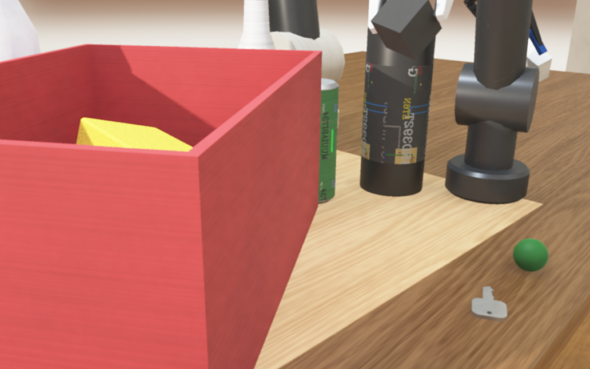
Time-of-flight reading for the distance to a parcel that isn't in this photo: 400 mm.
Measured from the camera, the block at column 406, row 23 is 314 mm away.
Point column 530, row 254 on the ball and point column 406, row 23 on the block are 277 mm apart.
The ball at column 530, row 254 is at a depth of 502 mm.
